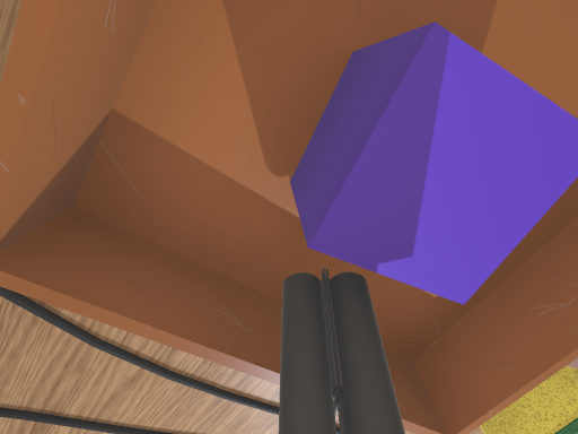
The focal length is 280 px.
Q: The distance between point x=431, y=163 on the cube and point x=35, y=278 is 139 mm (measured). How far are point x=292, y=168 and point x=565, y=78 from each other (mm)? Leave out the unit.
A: 138
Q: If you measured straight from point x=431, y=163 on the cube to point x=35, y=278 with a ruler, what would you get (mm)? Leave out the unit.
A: 139
